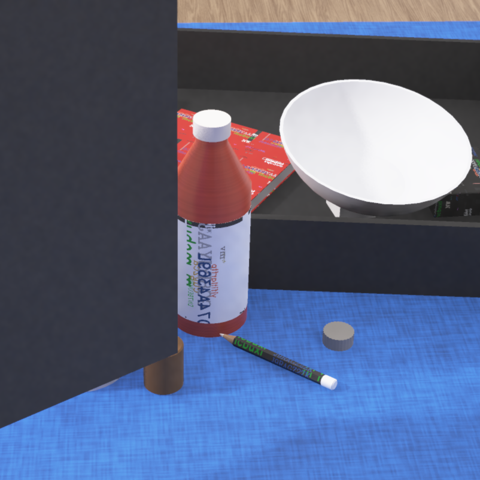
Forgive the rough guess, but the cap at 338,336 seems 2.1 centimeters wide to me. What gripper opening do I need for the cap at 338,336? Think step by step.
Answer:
Depth ≈ 106.4 cm
Edges: (322, 335), (353, 337)
Size in pixels = sqrt((353 - 322)^2 + (337 - 335)^2) = 31 px
Focal length ≈ 1260 px
Physical size = depth * size in pixels / focal length = 106.4 * 31 / 1260 = 2.6 cm
